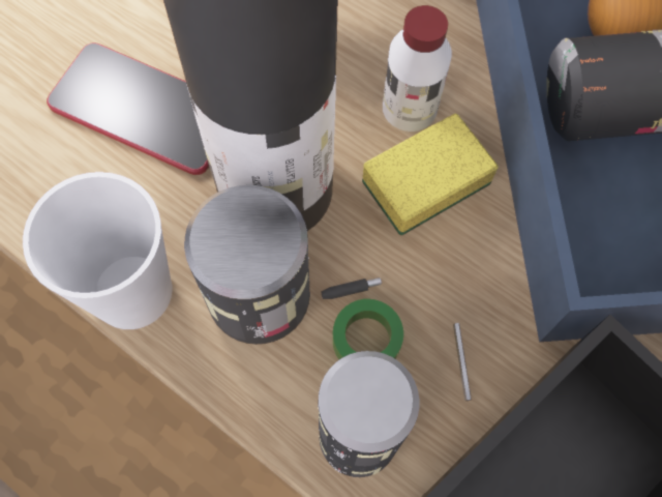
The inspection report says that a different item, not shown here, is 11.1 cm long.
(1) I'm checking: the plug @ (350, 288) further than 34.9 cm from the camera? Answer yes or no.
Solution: yes
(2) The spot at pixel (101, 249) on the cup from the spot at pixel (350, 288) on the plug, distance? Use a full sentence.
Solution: Between the spot at pixel (101, 249) on the cup and the spot at pixel (350, 288) on the plug, the distance is 17.8 cm.
